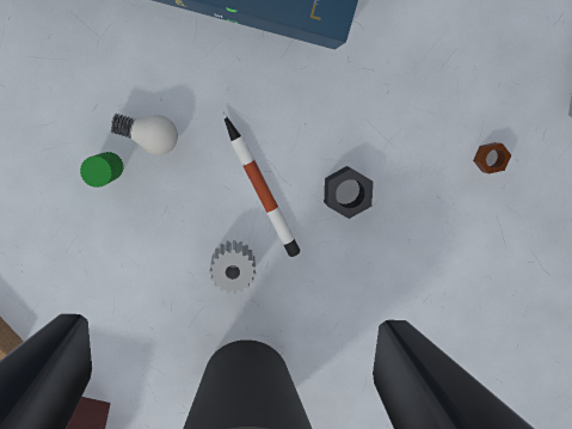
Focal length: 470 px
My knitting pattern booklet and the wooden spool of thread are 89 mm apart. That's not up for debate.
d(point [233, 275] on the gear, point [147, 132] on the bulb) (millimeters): 97
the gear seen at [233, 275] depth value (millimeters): 280
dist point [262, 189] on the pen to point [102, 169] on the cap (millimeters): 91
